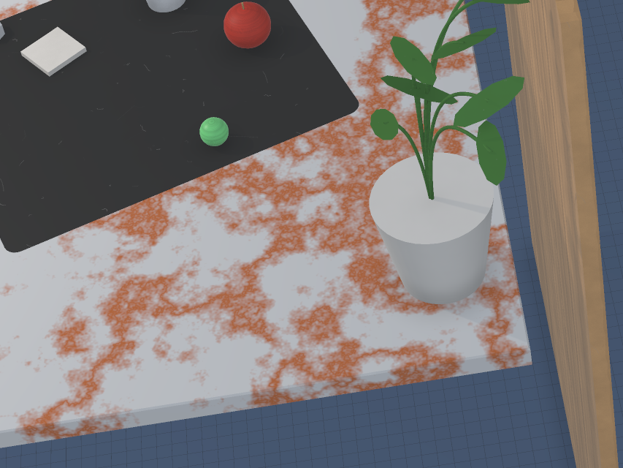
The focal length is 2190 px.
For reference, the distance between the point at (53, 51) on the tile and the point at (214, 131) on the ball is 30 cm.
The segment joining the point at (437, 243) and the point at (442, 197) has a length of 7 cm.
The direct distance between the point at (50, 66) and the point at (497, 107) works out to 82 cm.
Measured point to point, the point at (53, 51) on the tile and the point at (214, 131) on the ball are 30 cm apart.
